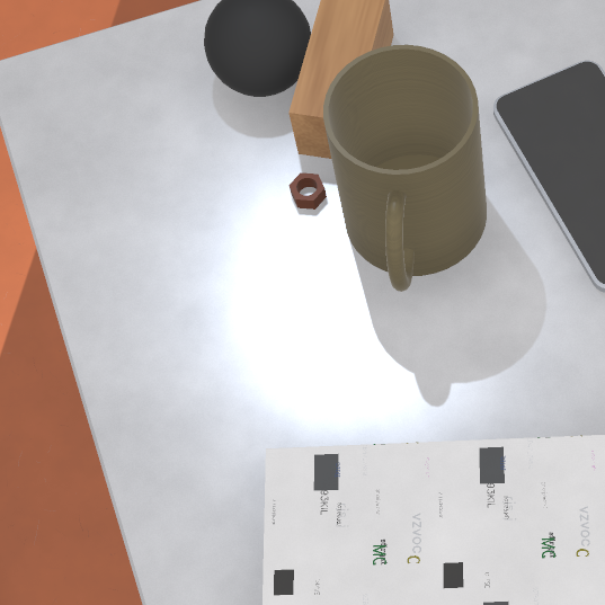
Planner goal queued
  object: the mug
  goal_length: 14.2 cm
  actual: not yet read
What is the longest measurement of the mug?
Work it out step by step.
Distance ≈ 117.1 cm
Endpoints: (388, 46), (433, 272)
Span in pixels = √((433 − 388)² + (272 − 46)²) = 230 px
Focal length ≈ 2000 px
Physical span = distance × span in pixels ÷ focal length = 117.1 × 230 ÷ 2000 = 13.5 cm
